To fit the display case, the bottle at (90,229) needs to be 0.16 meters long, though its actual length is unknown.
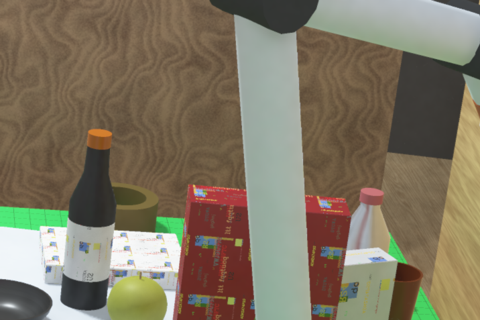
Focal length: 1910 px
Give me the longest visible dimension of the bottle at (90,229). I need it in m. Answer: 0.24
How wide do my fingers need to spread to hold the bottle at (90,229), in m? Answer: 0.06
